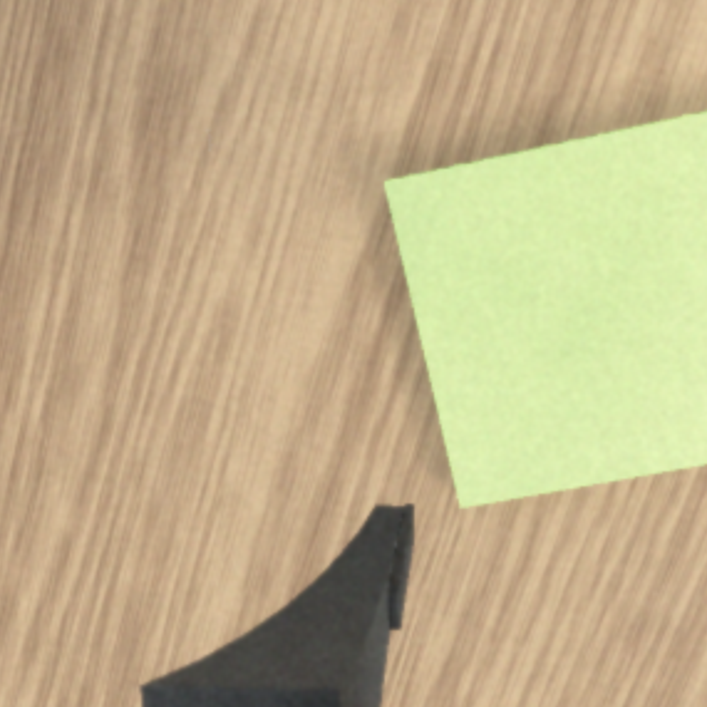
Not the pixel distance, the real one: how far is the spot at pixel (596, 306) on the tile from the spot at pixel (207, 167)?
Approximately 9.5 centimetres
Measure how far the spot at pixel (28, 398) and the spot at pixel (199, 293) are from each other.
Approximately 5.3 centimetres
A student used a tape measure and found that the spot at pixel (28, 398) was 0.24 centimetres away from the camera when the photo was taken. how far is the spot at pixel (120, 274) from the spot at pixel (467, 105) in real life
Approximately 9.2 centimetres
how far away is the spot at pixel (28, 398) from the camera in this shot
Roughly 21 centimetres. The 0.24 centimetres figure must have the wrong number or unit.
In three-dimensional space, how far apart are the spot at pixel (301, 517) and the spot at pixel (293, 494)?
Approximately 0.6 centimetres
